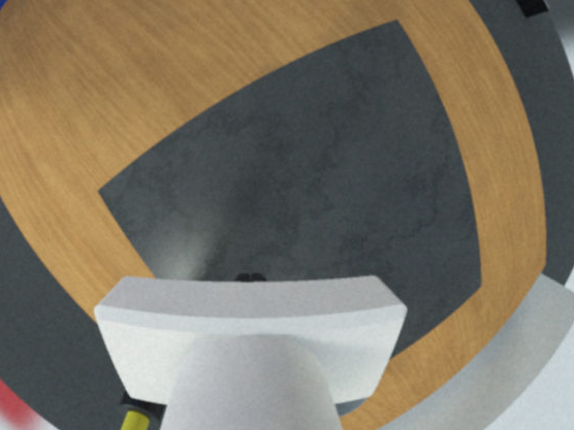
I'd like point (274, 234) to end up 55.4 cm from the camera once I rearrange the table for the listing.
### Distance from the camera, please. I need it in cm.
26.9 cm

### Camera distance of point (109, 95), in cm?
20 cm

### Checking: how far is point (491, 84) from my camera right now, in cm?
27.2 cm

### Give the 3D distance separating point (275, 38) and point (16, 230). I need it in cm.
181.4 cm

